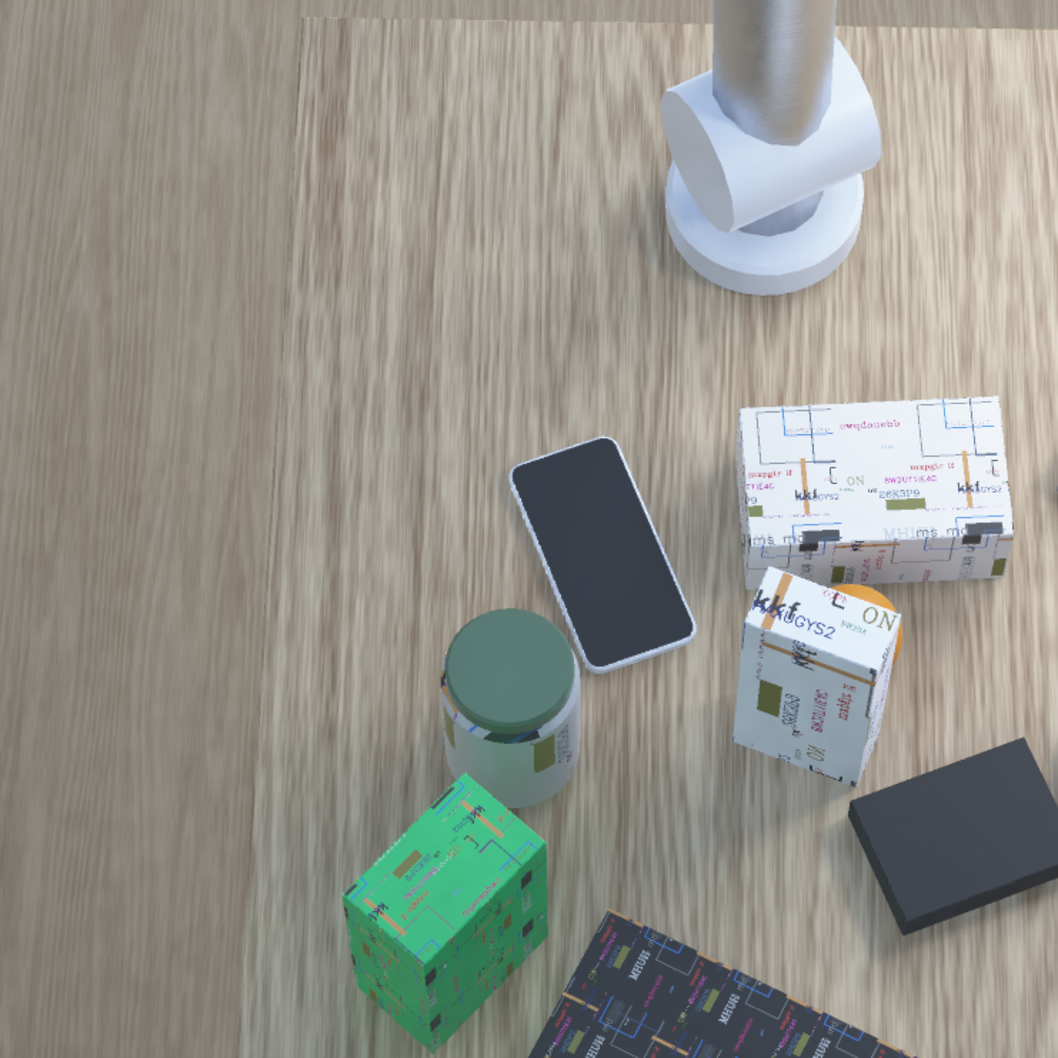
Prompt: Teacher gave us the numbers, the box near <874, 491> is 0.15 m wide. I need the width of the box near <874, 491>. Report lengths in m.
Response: No need to estimate: it's 0.15 m.

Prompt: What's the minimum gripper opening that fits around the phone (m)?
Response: 0.1 m

